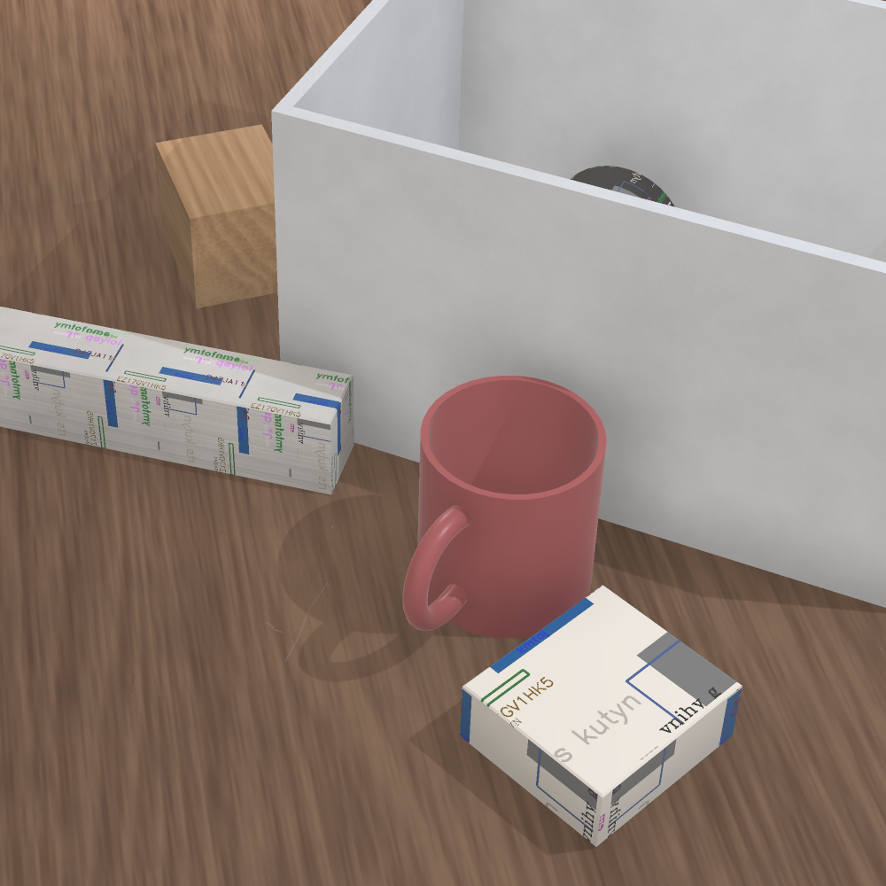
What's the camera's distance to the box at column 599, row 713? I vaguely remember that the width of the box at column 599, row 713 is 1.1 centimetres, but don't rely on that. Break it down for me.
Real span ~ 8.1 cm
Opposite edges: (520, 645), (681, 776)
Span in pixels = sqrt((681 - 520)**2 + (776 - 645)**2) = 208 px
Focal length ~ 2030 px
Distance = focal length * real span / span in pixels = 2030 * 8.1 / 208 = 79.1 cm
